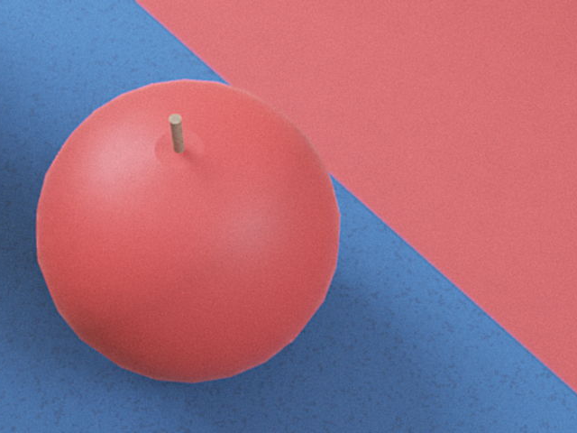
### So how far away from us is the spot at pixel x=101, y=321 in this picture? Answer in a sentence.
It's 203 mm away.

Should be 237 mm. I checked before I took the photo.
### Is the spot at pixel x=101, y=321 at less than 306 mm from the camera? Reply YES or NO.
YES.

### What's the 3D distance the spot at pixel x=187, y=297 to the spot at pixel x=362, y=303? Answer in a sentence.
It comes to 85 mm.

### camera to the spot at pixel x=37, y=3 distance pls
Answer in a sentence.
It's 364 mm away.

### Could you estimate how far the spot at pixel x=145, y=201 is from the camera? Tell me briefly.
228 mm from the camera.

